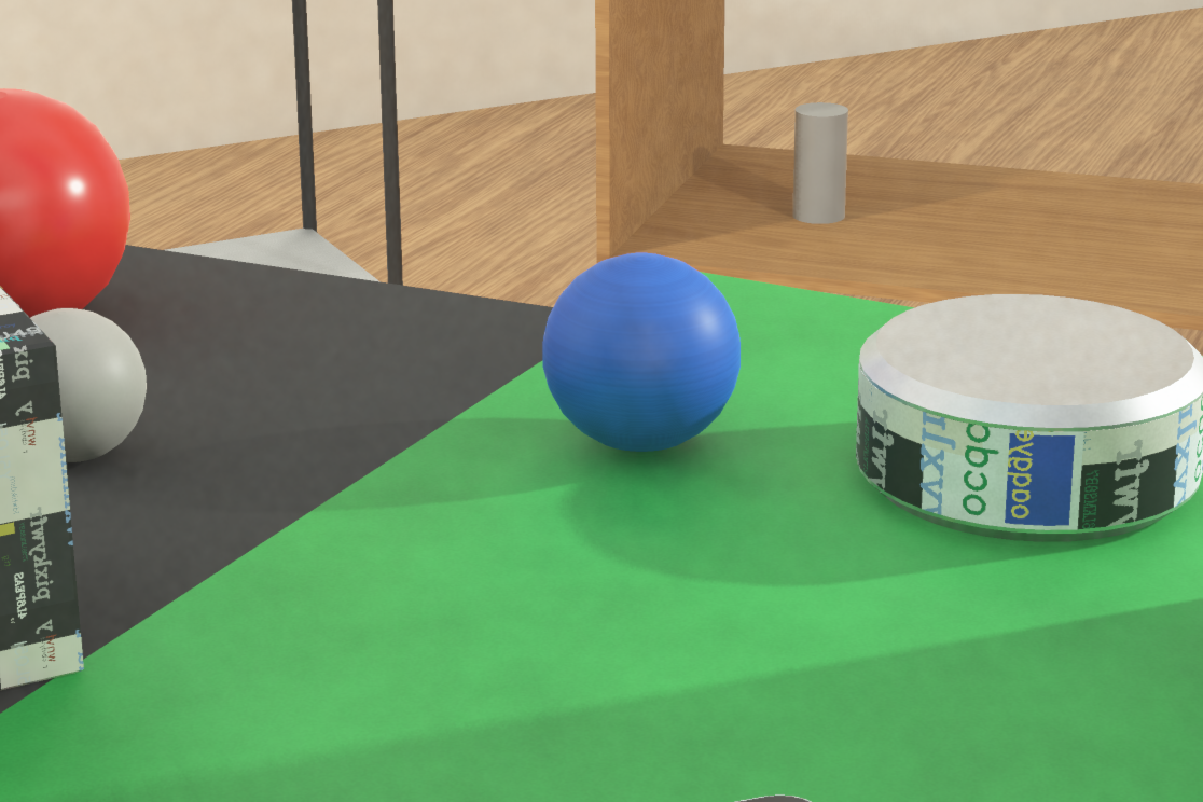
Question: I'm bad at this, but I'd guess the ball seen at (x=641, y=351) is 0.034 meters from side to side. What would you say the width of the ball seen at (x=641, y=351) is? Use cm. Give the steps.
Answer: Distance from the camera ≈ 64.2 cm
Endpoints: (542, 352), (740, 352)
Apparent size = 740 - 542 = 198 px
Focal length ≈ 2540 px
Actual size = distance from the camera * apparent size / focal length = 64.2 * 198 / 2540 = 5.0 cm
